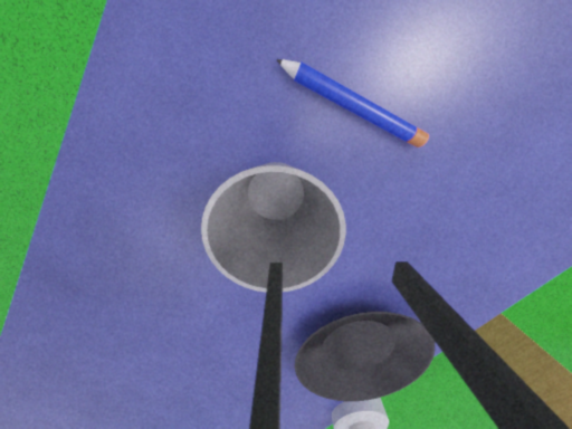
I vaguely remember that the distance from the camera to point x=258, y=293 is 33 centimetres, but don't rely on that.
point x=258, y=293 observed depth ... 24.4 centimetres.
